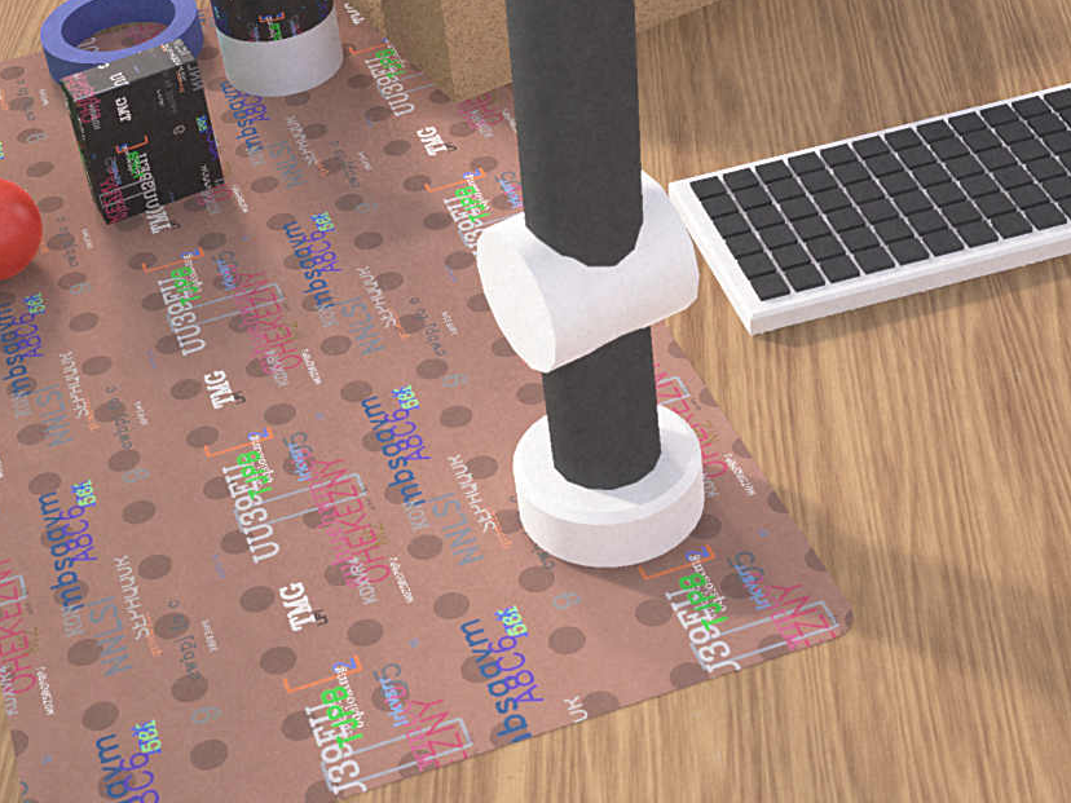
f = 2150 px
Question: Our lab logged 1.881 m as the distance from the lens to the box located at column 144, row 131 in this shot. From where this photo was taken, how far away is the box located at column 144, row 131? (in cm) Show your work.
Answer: Distance from the camera = 188.1 cm (as stated)
No estimate is needed, so the answer is 188.1 cm.
